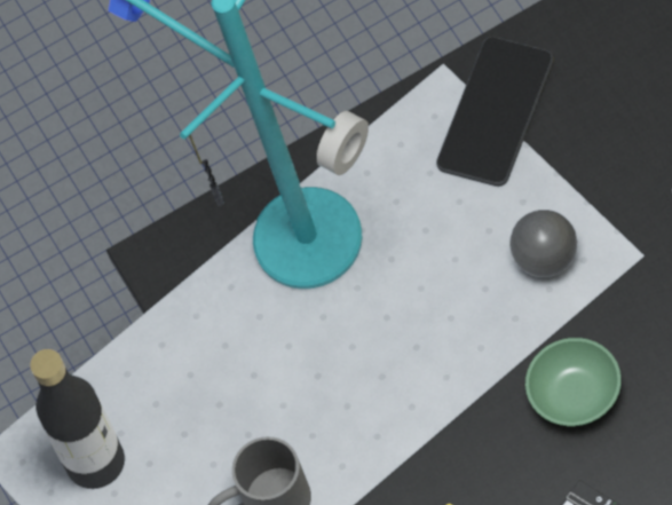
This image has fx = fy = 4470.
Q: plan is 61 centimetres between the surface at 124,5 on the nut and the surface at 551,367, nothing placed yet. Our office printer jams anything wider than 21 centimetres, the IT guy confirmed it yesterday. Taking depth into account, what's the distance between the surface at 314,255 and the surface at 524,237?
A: 22 centimetres.
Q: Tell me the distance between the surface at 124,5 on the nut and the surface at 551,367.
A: 56 centimetres.
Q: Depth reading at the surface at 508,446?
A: 432 centimetres.
